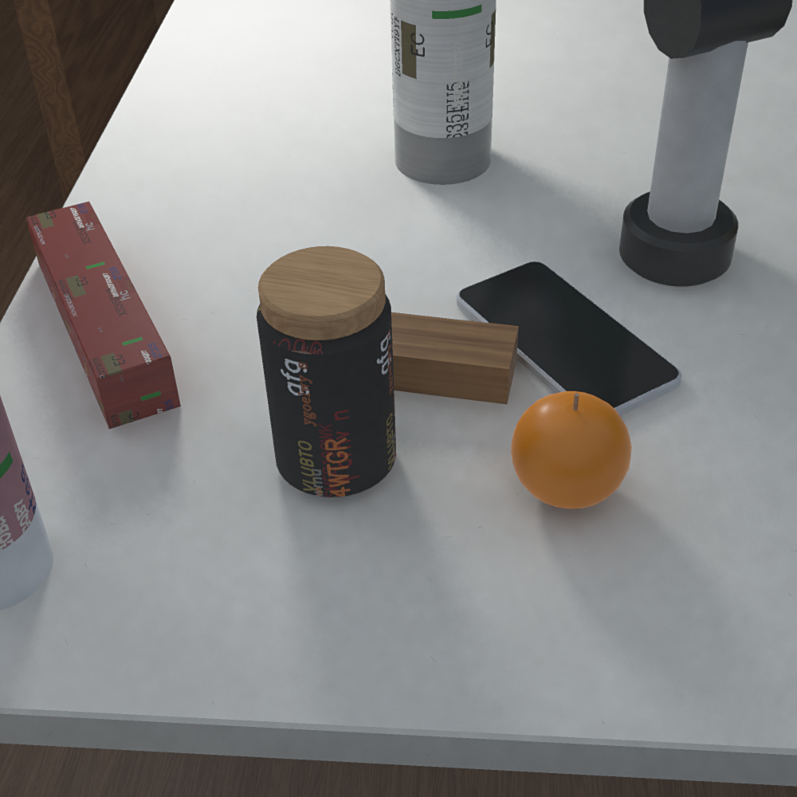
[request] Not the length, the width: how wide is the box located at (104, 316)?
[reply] 1.9 inches
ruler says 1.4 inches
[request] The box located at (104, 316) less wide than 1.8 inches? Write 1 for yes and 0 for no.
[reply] 1
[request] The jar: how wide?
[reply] 2 inches
